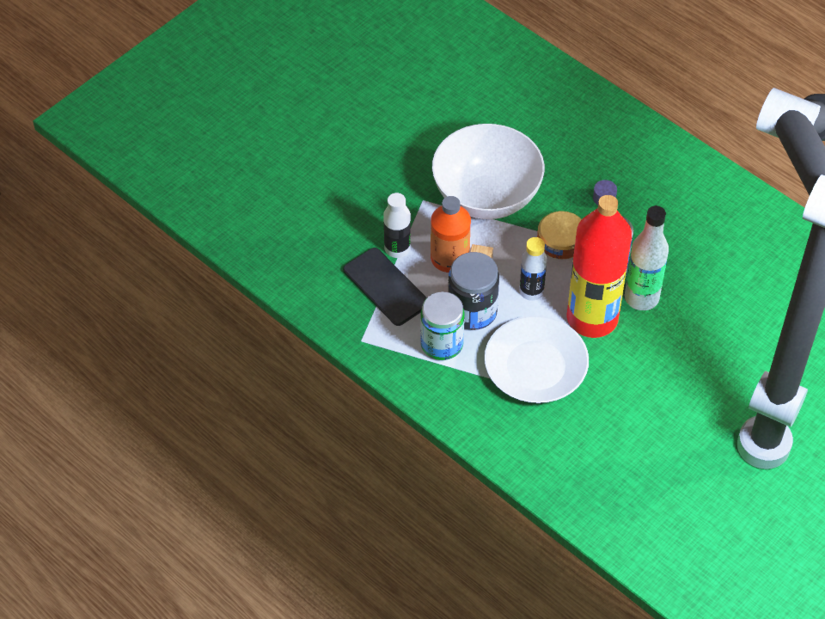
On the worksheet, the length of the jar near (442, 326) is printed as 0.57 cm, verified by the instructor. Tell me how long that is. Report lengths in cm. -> I think there's been a mix-up: it looks like 12 cm, not 0.57 cm.
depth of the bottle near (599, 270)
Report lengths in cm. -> 284 cm
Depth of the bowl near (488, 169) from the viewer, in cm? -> 320 cm
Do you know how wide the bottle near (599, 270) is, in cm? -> 9 cm
